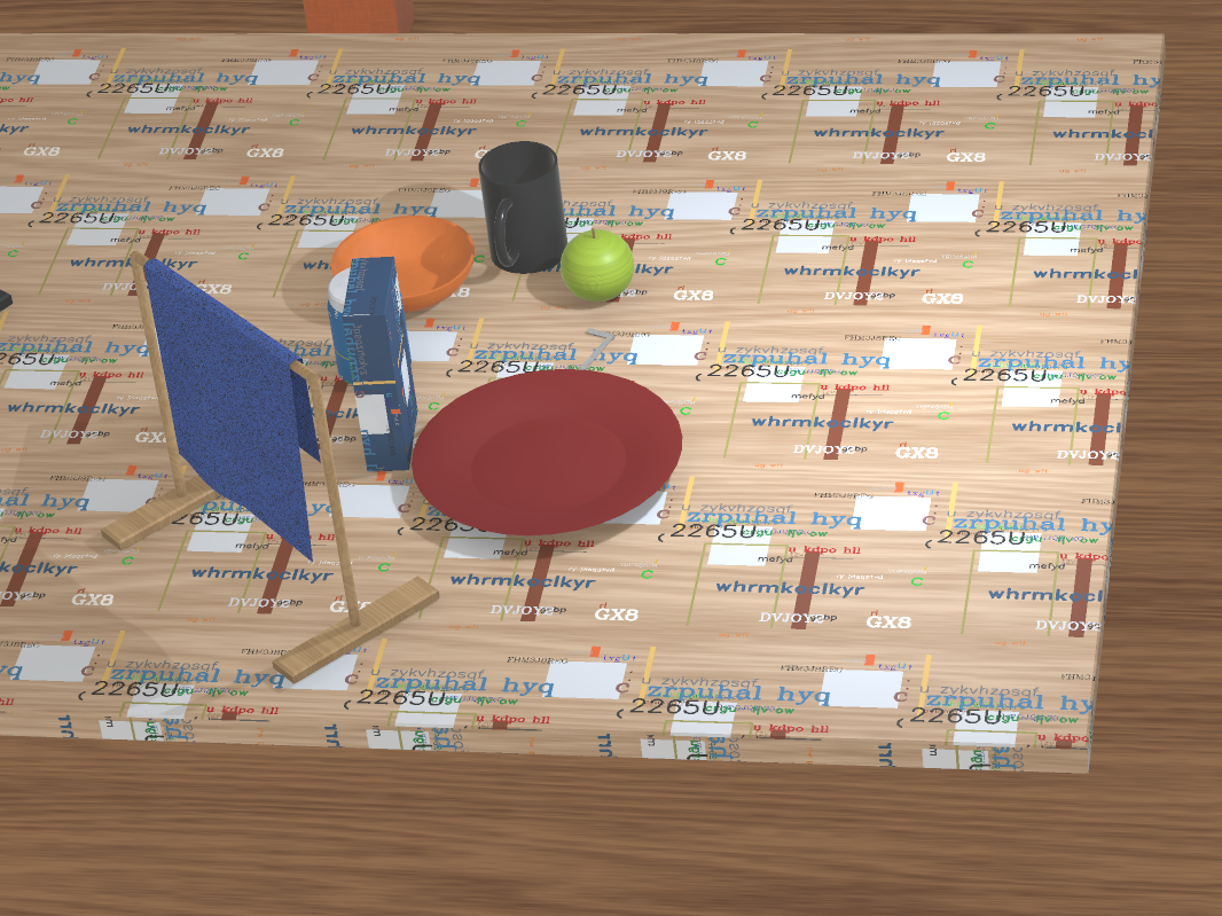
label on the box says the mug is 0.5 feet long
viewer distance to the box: 15.5 feet
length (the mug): 0.5 feet
